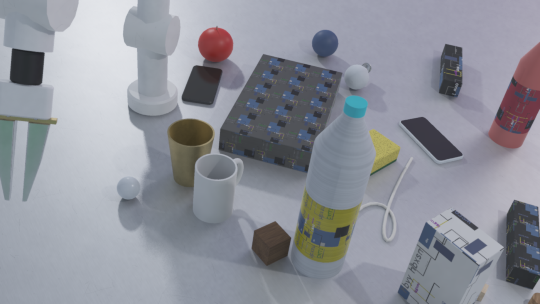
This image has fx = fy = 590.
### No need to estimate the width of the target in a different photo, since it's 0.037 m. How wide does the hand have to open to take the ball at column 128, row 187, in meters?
0.039 m

